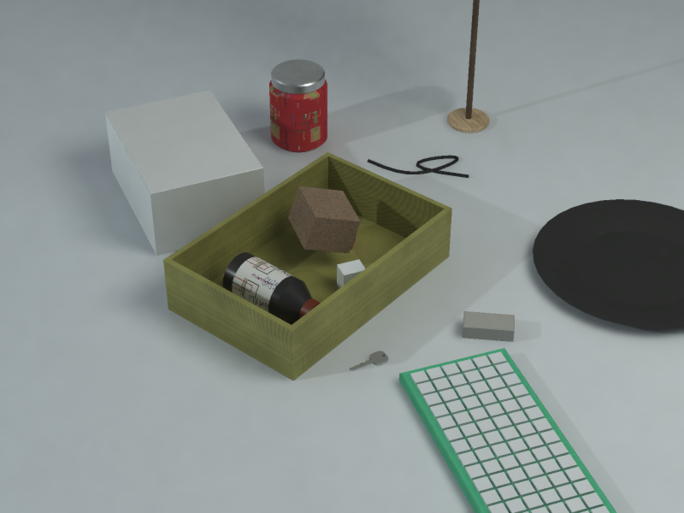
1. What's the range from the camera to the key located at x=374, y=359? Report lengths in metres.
1.55
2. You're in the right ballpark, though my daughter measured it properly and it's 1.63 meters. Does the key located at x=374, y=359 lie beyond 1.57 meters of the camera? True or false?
True.
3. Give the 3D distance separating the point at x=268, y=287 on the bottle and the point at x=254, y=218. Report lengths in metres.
0.15
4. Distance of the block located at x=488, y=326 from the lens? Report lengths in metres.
1.65
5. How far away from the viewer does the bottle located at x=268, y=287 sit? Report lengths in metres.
1.66
